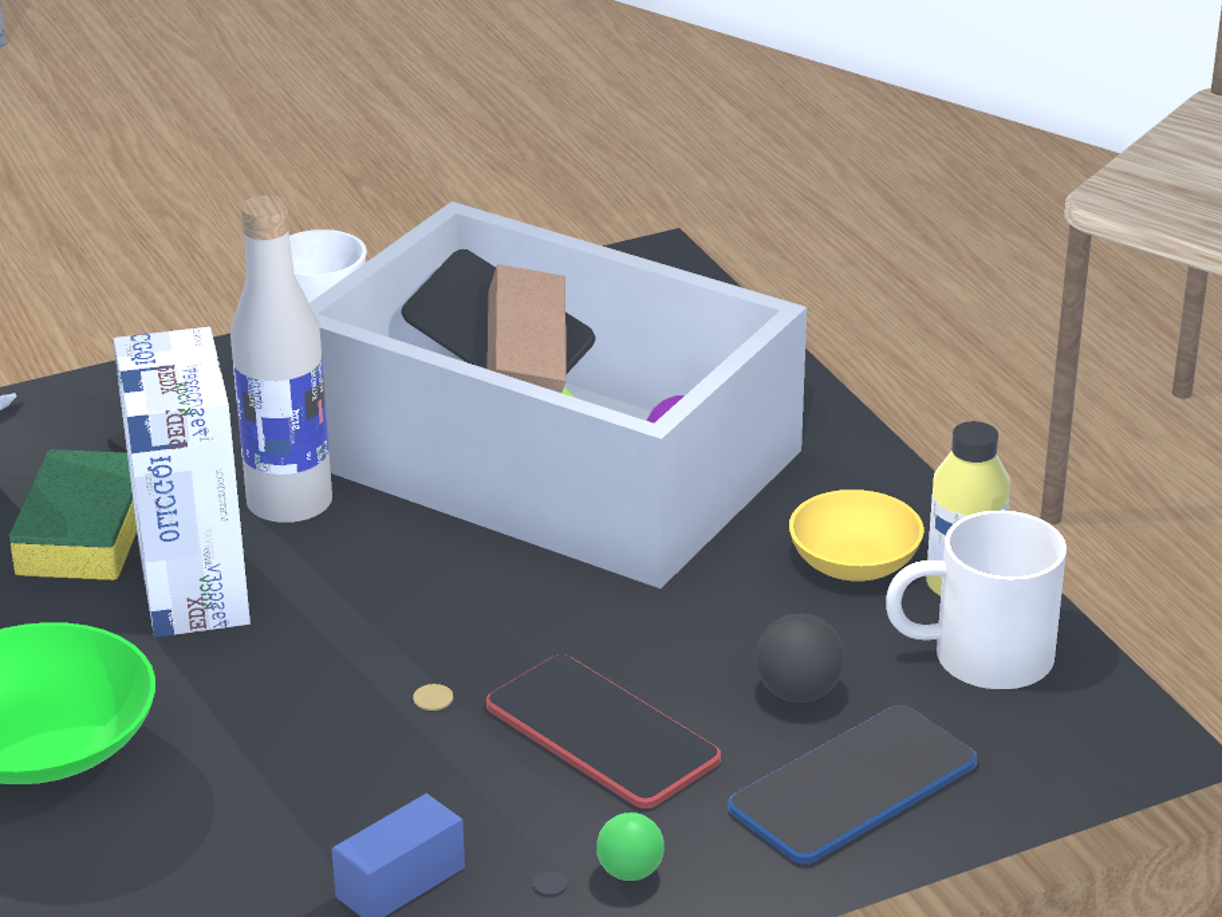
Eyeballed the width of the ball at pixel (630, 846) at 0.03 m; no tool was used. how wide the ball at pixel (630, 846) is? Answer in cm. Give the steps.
Distance from the camera ≈ 164.4 cm
Endpoints: (606, 823), (653, 869)
Size in the image = sqrt((653 - 606)^2 + (869 - 823)^2) = 66 px
Focal length ≈ 2820 px
True size = distance from the camera * size in the image / focal length = 164.4 * 66 / 2820 = 3.8 cm
